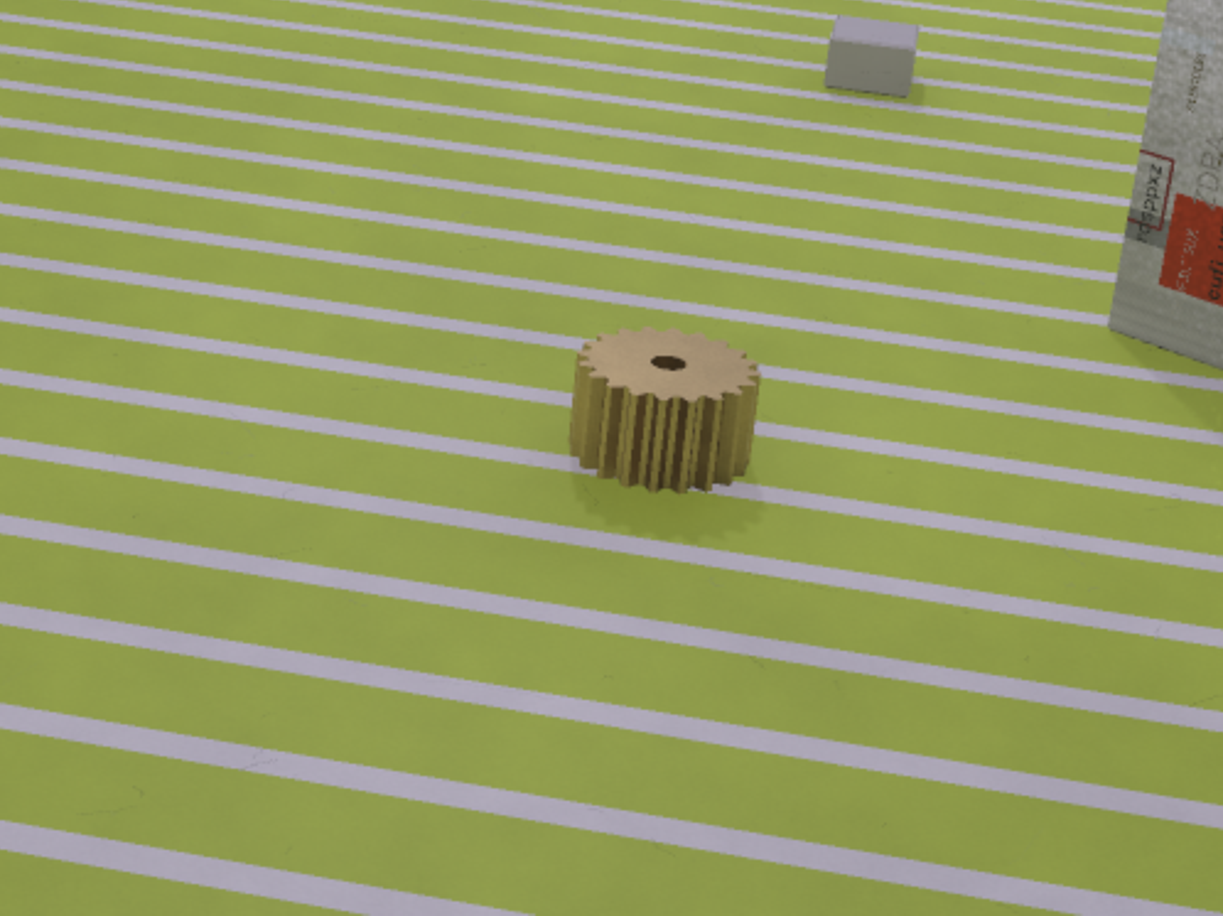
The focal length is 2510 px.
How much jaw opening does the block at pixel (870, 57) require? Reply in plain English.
Roughly 1 inch.
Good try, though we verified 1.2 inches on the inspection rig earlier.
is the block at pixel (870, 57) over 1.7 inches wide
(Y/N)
N
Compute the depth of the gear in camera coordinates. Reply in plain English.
Depth: 22.8 inches.
